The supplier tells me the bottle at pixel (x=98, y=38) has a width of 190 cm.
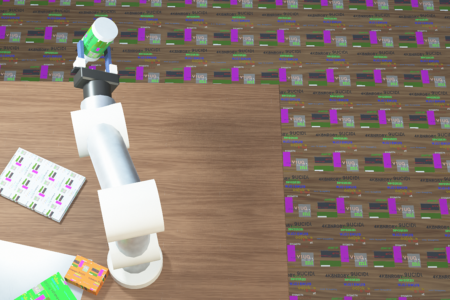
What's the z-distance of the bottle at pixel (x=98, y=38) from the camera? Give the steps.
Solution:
190 cm can't be right, so I'll go by the picture.
Real size ≈ 6.0 cm
Edges: (86, 33), (106, 48)
Size in pixels = sqrt((106 - 86)^2 + (48 - 33)^2) = 25 px
Focal length ≈ 860 px
Depth = focal length * real size / size in pixels = 860 * 6.0 / 25 = 206.4 cm
